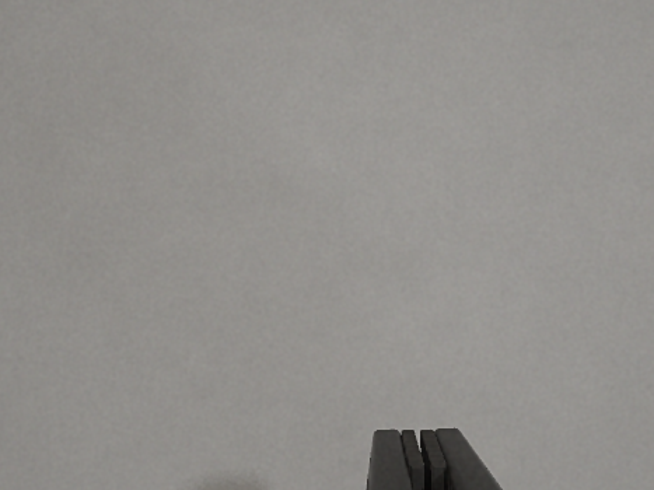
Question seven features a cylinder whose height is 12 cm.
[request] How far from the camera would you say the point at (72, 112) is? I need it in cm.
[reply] Close to 27 cm.
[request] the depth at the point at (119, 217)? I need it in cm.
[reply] Around 23.6 cm.
